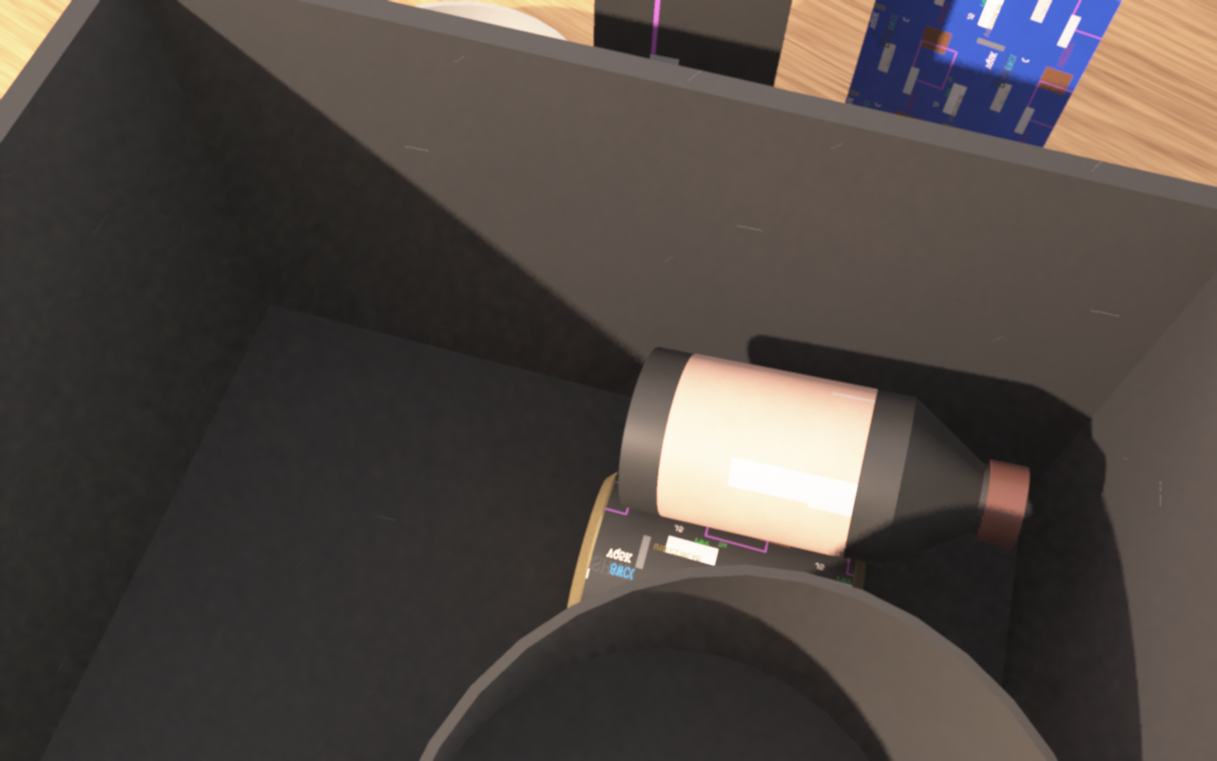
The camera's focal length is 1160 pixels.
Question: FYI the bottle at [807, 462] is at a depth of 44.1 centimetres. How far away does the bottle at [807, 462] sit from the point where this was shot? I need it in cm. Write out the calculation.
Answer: Distance from the camera = 44.1 cm (given)
No estimate is needed, so the answer is 44.1 cm.
